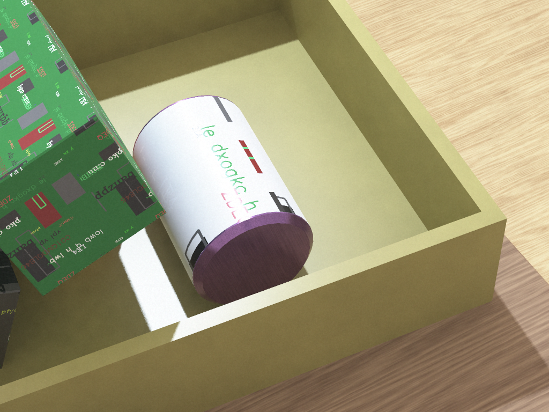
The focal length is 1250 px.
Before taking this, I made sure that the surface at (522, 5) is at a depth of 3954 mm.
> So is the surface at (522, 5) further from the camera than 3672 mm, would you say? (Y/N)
Y
